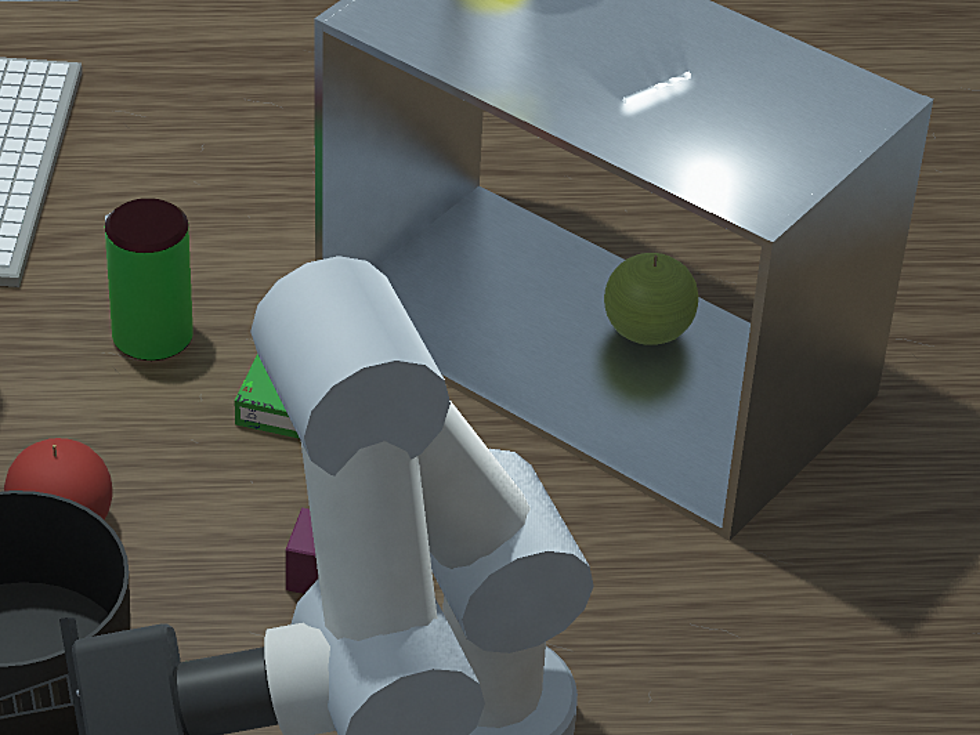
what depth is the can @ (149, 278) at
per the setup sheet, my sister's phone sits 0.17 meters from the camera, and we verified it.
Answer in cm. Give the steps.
Real size ≈ 6.4 cm
Edges: (108, 280), (190, 277)
Size in the image = √((190 - 108)² + (280 - 277)²) = 82 px
Focal length ≈ 2810 px
Depth = focal length × real size / size in the image = 2810 × 6.4 / 82 = 219.3 cm
